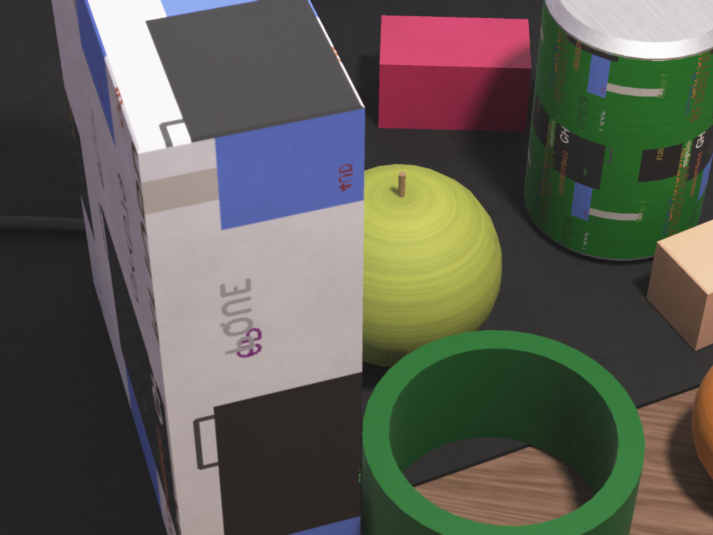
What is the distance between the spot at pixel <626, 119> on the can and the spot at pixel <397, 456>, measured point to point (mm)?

153 mm

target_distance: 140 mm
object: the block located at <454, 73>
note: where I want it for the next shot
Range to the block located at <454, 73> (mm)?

712 mm

